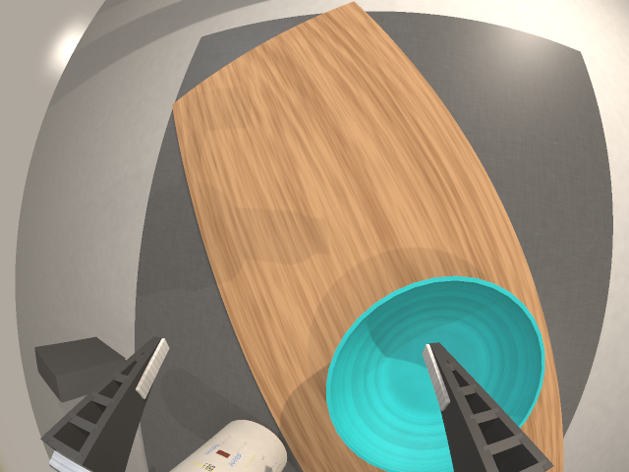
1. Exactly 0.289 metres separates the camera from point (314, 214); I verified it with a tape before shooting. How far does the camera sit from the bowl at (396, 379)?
0.245 metres
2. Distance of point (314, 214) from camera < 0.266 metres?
no
